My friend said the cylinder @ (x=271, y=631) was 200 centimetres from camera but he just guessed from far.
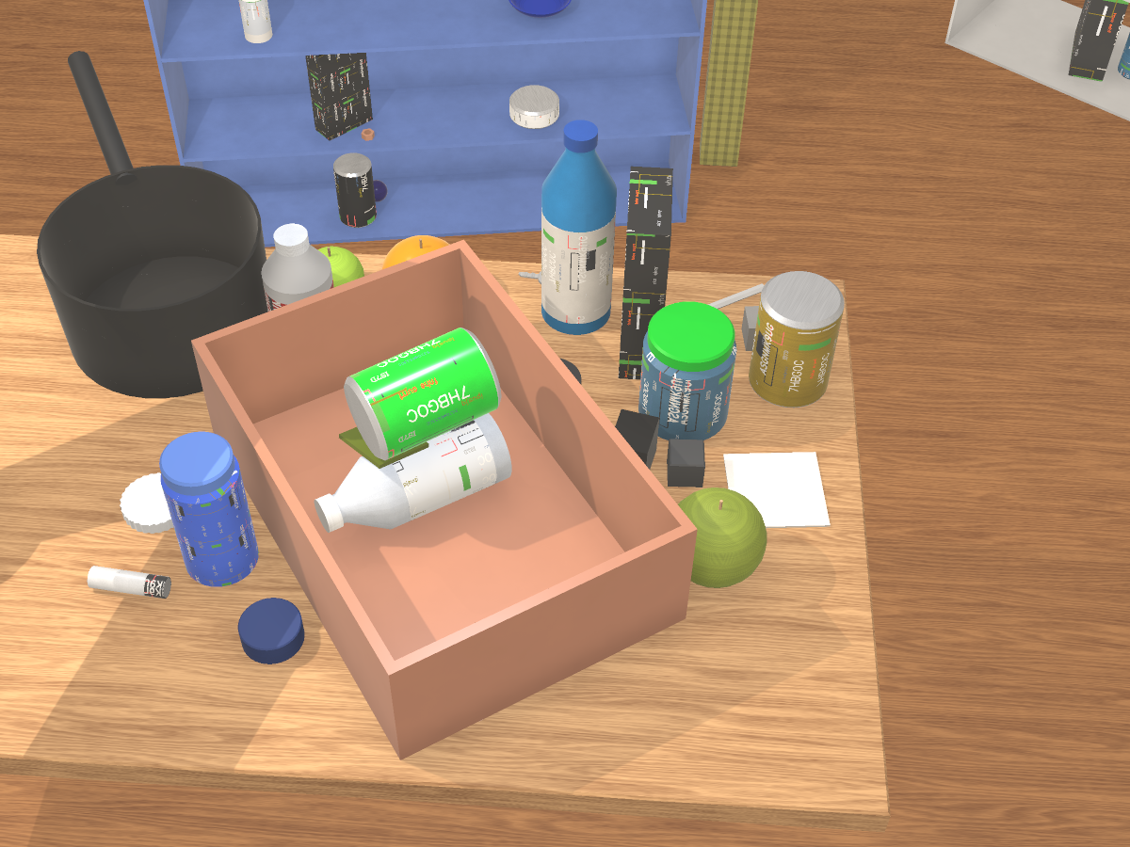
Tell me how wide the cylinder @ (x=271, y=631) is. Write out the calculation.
Depth: about 119.4 cm
Edges: (240, 638), (303, 623)
Span in the image = sqrt((303 - 240)^2 + (638 - 623)^2) = 65 px
Focal length: about 1500 px
Actual span = depth * span in the image / focal length = 119.4 * 65 / 1500 = 5.2 cm
